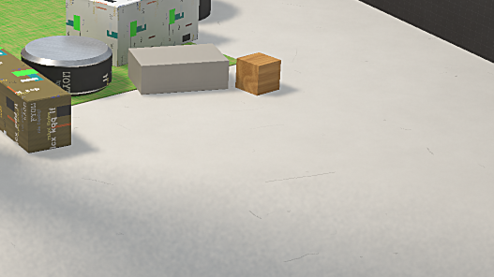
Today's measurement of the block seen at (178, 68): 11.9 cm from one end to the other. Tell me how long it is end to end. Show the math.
Physical span = 11.9 cm (from the question)
There's nothing to calculate: the length is 11.9 cm.
